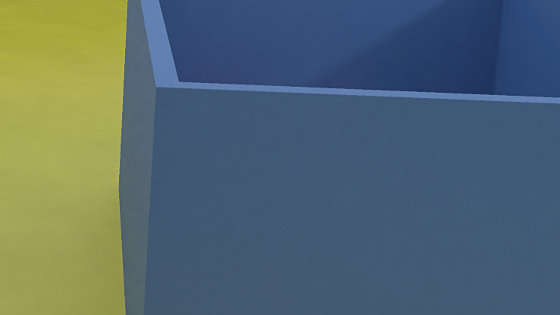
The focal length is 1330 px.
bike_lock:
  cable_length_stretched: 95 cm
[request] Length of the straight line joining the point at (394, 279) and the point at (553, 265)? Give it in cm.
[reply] 6.5
